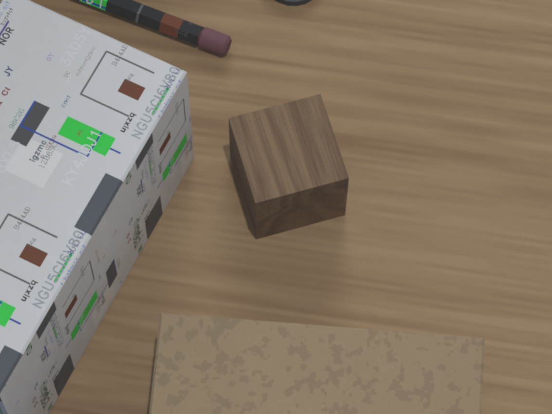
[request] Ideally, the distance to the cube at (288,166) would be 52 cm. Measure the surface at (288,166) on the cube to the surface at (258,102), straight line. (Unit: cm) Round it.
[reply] ~5 cm
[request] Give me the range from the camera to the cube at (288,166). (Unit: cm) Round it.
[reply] ~65 cm
